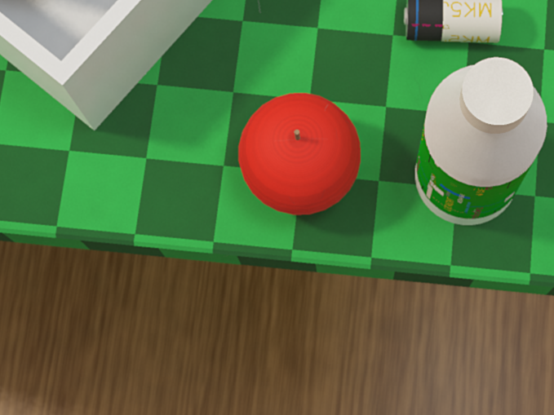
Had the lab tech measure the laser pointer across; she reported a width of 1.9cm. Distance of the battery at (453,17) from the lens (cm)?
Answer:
Measured from the camera, the battery at (453,17) is 63.1 centimeters away.
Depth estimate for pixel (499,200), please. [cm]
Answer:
The camera is separated from pixel (499,200) by 58.5 centimeters.
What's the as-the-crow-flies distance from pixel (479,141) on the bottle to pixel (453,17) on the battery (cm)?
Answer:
From pixel (479,141) on the bottle to pixel (453,17) on the battery it is 13.2 centimeters.
